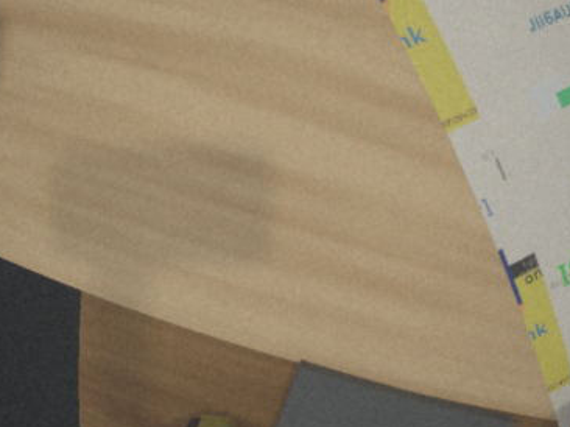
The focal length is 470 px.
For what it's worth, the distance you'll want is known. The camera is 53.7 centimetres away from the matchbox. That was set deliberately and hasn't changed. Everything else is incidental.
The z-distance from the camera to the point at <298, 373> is 10.3 centimetres.
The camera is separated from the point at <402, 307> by 10 centimetres.
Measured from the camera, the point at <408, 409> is 10.2 centimetres away.
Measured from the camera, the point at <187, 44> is 9.2 centimetres away.
